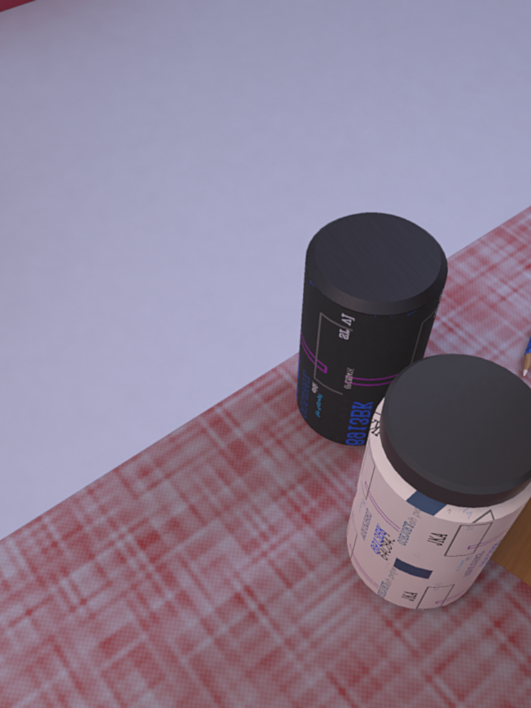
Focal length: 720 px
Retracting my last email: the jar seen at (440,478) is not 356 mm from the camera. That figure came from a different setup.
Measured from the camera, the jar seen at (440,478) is 256 mm away.
